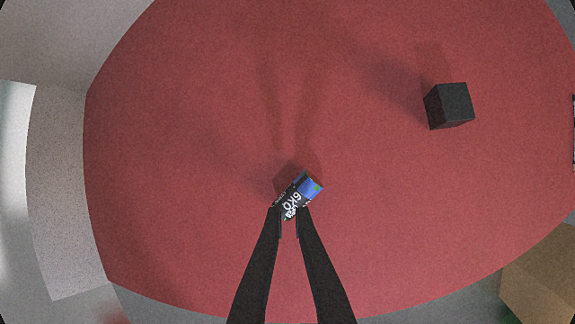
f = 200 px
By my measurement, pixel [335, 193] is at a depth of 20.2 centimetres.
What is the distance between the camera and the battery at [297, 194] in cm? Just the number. 18.9
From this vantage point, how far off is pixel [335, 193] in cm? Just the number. 20.2
